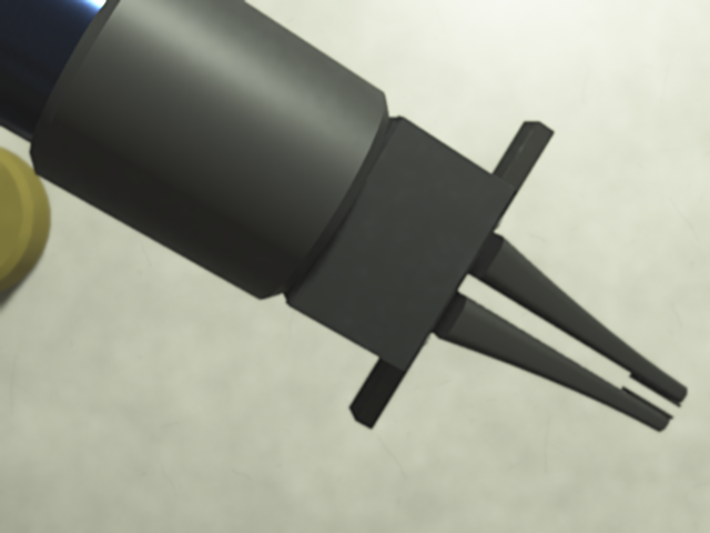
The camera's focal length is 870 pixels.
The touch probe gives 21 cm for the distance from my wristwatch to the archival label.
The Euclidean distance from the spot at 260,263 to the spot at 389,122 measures 5 cm.
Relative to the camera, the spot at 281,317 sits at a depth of 48 cm.
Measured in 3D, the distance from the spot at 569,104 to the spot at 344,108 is 32 cm.
